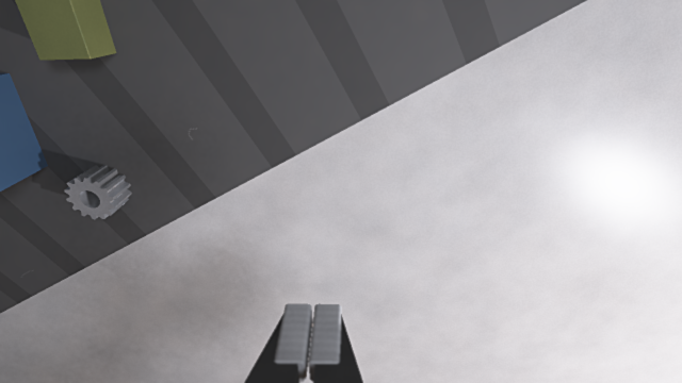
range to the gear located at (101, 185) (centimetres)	19.2
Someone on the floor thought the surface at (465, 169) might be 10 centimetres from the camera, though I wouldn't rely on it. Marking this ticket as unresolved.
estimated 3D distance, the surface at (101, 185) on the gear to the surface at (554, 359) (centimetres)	33.2
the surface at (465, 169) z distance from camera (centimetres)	19.7
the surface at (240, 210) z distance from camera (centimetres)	21.4
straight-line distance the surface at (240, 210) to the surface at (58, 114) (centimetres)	10.8
